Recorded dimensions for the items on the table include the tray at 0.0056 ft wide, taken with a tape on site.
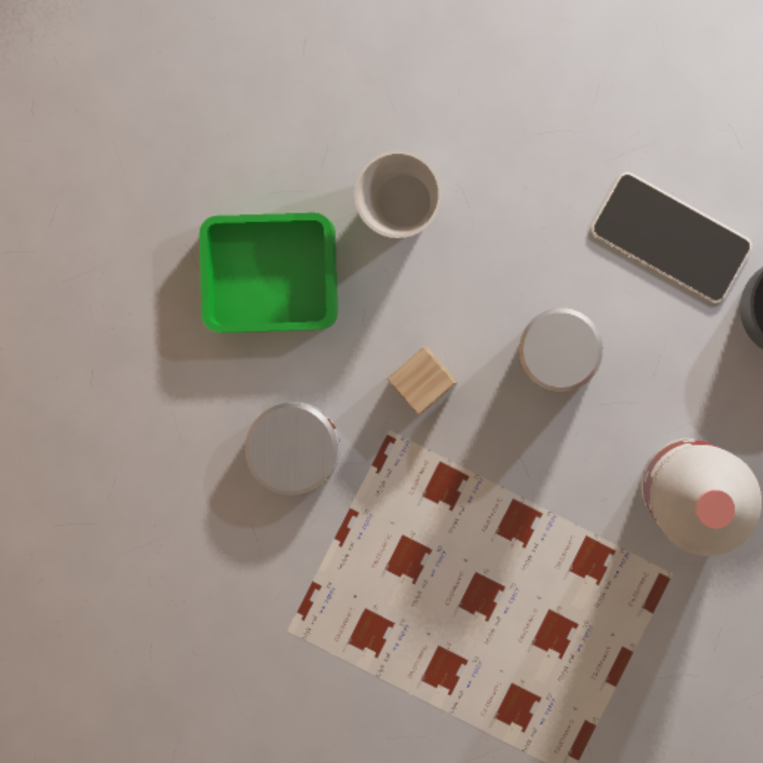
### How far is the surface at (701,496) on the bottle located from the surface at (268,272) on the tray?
1.7 ft

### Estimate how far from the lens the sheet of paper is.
6.1 ft

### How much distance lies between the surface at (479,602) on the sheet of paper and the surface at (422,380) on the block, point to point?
0.7 ft

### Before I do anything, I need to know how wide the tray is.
It looks closer to 0.4 ft, so I'd double-check that 0.0056 ft.

